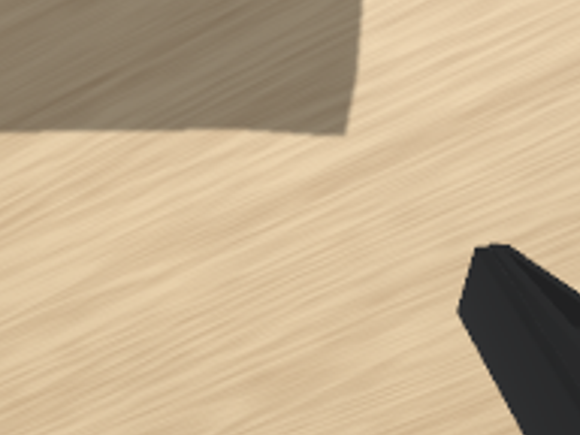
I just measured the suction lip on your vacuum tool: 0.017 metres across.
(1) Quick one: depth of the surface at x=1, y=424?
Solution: 0.184 metres.
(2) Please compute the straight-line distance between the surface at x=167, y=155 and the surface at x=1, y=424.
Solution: 0.075 metres.
